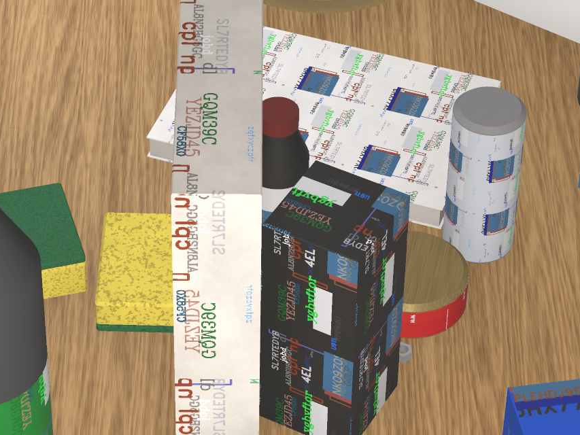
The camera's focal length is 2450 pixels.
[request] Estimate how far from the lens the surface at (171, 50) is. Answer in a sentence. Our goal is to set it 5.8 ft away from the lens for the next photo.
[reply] In camera coordinates, the surface at (171, 50) has a depth of 6.6 ft.
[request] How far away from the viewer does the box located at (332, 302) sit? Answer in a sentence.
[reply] The box located at (332, 302) sits 5.2 ft from the camera.
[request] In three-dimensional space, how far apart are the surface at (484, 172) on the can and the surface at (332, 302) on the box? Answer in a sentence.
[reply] A string stretched from the surface at (484, 172) on the can to the surface at (332, 302) on the box would measure 0.7 ft.
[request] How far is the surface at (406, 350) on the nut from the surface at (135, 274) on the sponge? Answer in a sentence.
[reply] The straight-line distance between the surface at (406, 350) on the nut and the surface at (135, 274) on the sponge is 0.7 ft.
